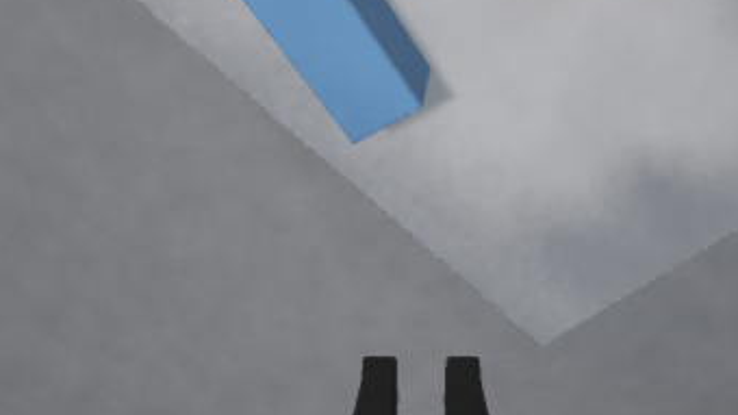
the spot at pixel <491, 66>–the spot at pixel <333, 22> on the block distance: 74 millimeters.
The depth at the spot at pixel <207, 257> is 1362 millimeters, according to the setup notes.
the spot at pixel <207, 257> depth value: 1362 millimeters.
